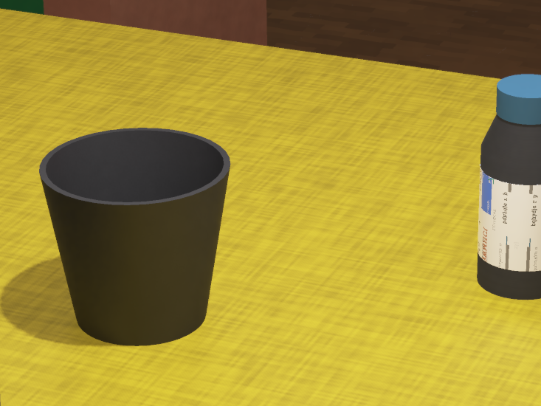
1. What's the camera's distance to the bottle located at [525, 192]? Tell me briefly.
990 mm from the camera.
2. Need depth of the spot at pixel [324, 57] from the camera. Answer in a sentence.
Its depth is about 1307 mm.
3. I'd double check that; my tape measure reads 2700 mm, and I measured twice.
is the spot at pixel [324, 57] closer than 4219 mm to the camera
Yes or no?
Yes.
